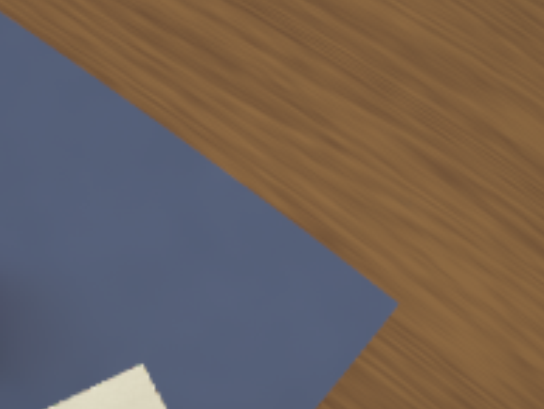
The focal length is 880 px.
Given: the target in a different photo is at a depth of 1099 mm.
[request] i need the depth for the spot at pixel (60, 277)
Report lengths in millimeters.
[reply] 203
